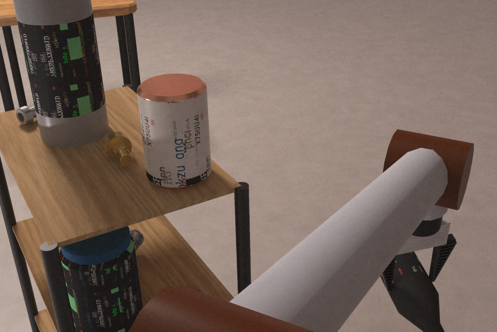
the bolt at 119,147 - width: 2.9 cm
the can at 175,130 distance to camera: 63.5 cm
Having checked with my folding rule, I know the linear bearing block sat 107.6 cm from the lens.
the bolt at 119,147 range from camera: 71.6 cm
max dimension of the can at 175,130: 12.6 cm
